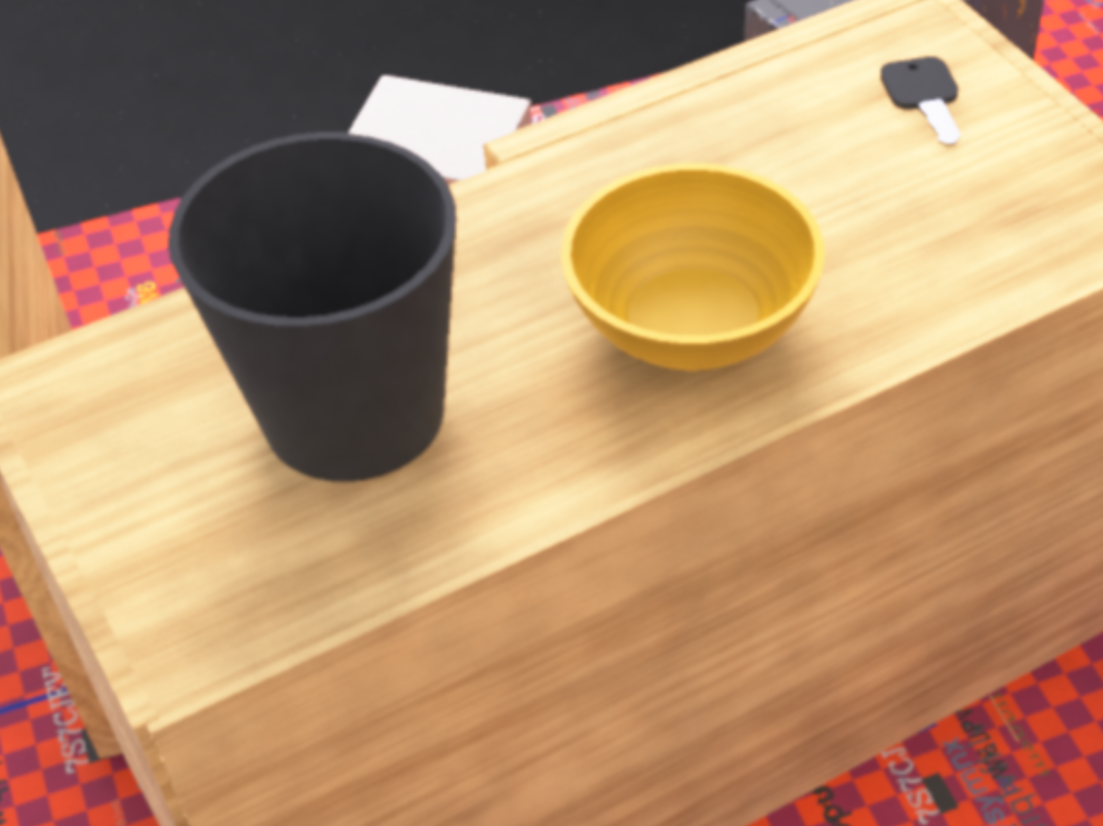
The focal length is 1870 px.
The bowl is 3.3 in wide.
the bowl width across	3.3 in
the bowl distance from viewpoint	25.4 in
